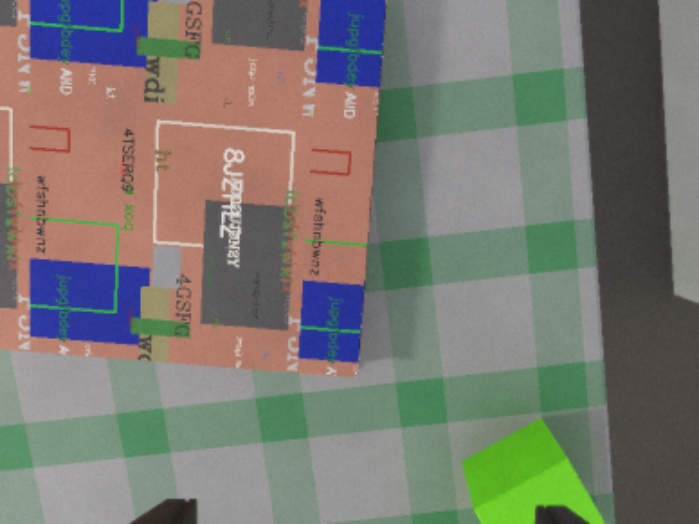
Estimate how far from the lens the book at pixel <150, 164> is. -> Close to 0.212 m.
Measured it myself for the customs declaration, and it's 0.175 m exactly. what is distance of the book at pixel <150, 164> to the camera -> 0.175 m, as you mentioned.
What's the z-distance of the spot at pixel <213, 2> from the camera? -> That's 0.168 m.
